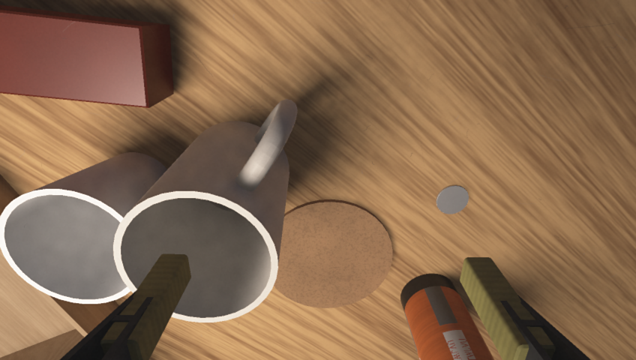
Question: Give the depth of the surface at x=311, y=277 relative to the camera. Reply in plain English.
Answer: Its depth is about 282mm.

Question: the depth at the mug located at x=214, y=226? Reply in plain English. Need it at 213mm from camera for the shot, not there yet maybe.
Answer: The mug located at x=214, y=226 sits about 233mm away.

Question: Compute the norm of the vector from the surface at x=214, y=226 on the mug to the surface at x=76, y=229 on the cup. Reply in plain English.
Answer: That's roughly 82mm.

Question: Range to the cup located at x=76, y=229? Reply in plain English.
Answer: Looks like 218mm.

